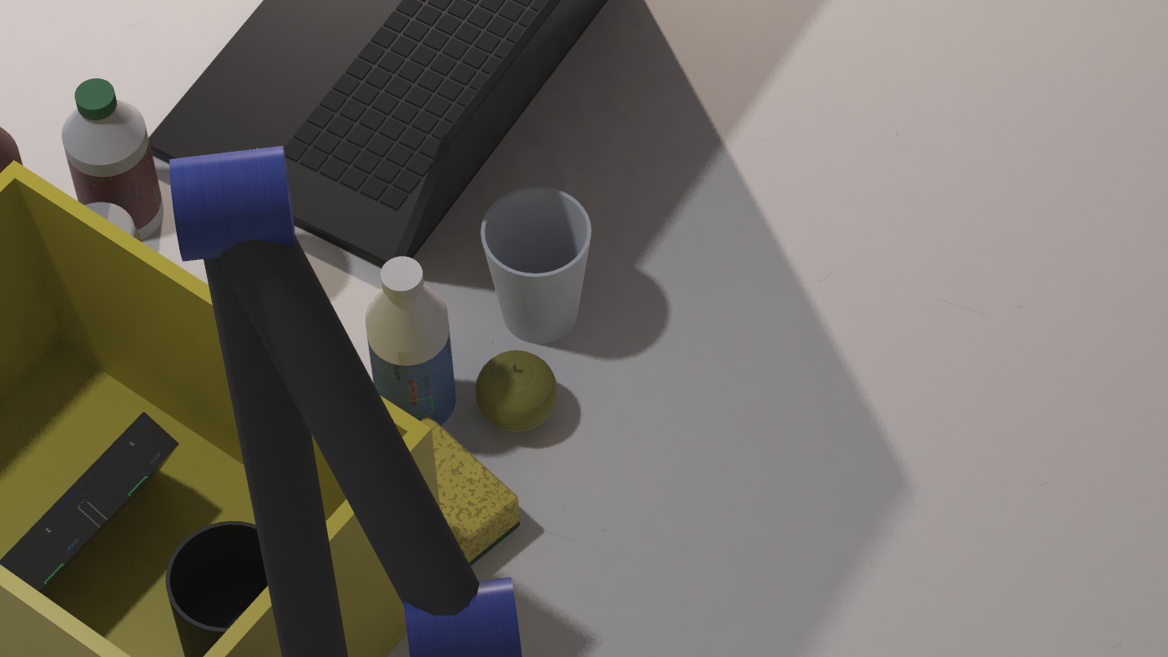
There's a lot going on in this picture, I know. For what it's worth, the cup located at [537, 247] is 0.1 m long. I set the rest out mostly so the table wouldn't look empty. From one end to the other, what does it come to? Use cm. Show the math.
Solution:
Real size = 10.0 cm (your figure)
There's nothing to calculate: the length is 10.0 cm.
